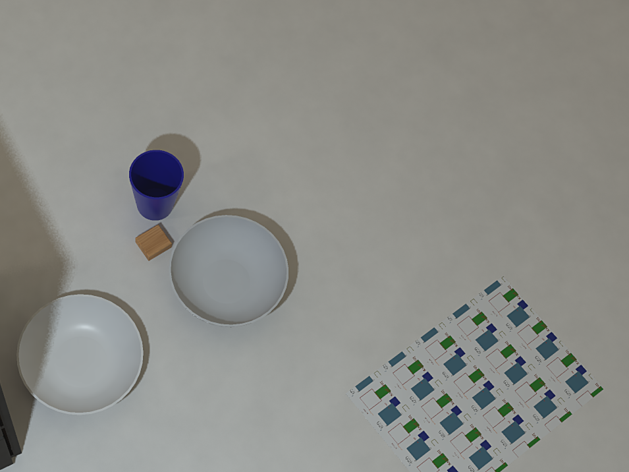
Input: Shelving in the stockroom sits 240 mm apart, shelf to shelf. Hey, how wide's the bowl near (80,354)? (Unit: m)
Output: 0.17 metres
